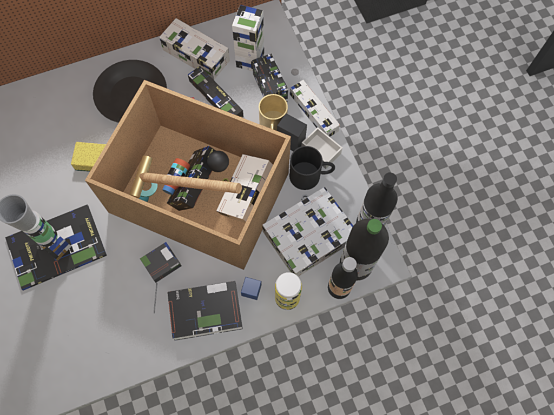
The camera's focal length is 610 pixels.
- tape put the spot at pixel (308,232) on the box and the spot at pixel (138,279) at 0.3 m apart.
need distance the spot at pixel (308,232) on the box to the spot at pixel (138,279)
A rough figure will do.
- Using the given value, 0.3 m.
